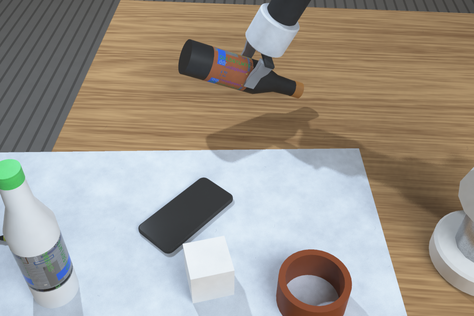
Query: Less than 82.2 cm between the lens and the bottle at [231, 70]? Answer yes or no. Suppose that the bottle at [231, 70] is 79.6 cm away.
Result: yes
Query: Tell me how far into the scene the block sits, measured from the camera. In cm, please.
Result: 60.2 cm
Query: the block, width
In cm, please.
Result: 5.4 cm
